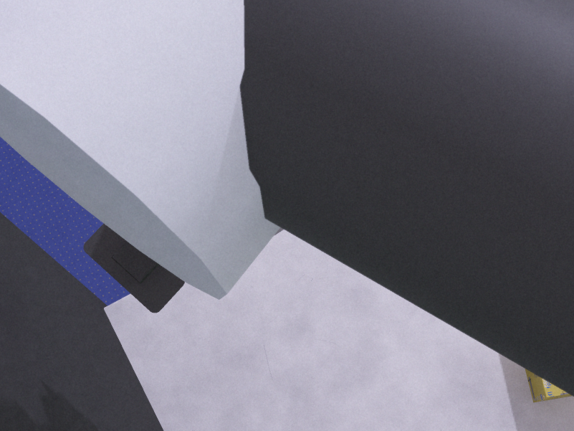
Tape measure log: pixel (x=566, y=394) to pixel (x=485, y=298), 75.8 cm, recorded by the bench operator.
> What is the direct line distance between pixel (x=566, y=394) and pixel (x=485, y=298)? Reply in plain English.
Straight line: 75.8 cm.
